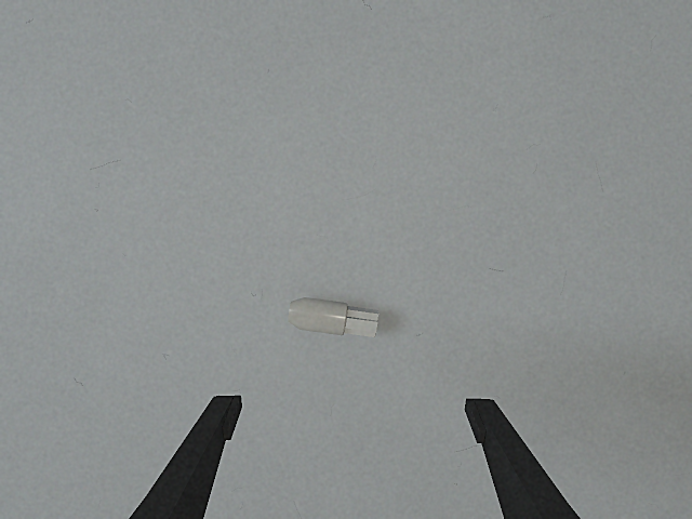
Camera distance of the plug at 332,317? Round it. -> About 19 cm.
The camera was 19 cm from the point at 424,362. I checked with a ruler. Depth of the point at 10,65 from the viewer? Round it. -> About 17 cm.
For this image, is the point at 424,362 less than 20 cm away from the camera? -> Yes.
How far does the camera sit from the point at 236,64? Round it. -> About 17 cm.
